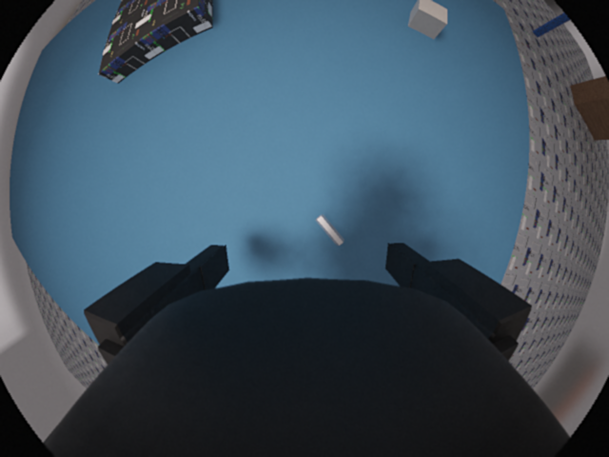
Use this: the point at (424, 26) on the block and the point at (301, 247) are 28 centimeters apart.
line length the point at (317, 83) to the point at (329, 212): 12 centimeters
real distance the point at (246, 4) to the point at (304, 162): 22 centimeters
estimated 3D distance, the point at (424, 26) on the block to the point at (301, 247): 28 centimeters
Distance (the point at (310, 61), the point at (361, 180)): 13 centimeters
